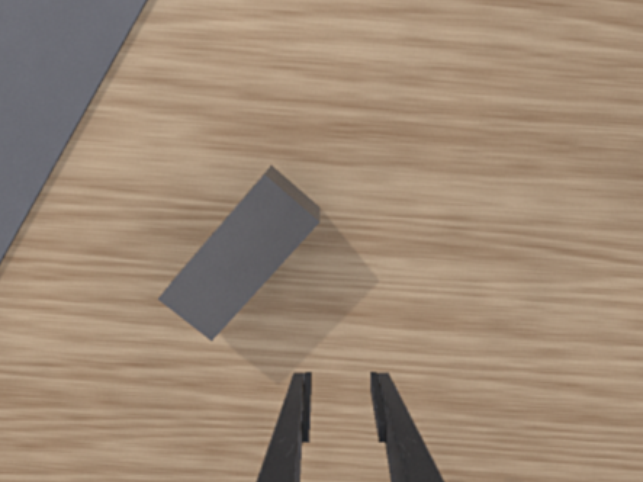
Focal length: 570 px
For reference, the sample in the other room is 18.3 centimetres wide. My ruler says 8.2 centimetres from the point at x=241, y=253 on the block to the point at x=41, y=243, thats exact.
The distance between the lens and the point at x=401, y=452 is 11.2 centimetres.
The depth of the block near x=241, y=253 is 18.9 centimetres.
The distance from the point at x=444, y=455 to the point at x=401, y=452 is 13.8 centimetres.
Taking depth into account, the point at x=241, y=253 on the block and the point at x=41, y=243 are 8.2 centimetres apart.
